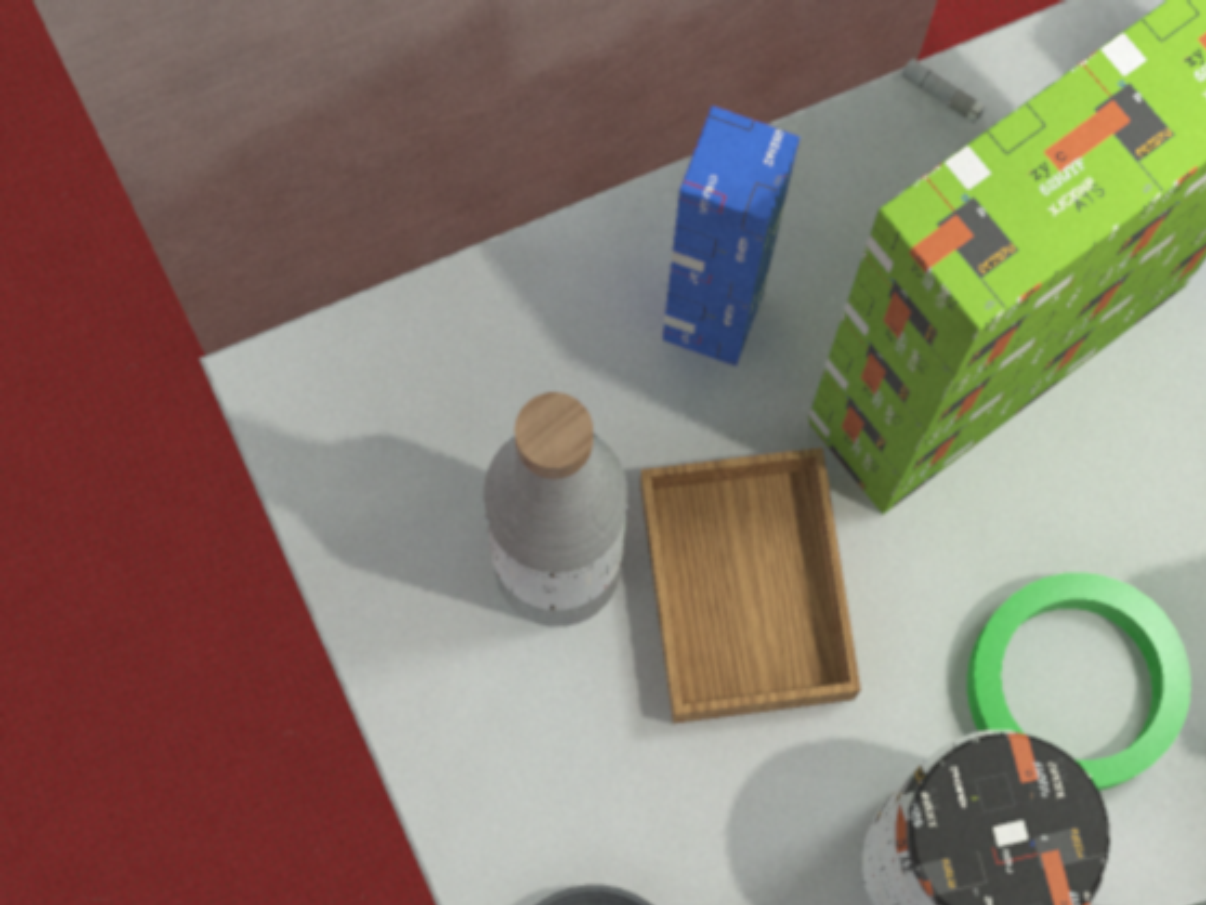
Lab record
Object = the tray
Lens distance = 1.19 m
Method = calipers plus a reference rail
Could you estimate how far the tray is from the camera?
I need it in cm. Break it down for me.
Depth = 119.0 cm (as stated)
Answer: 119.0 cm
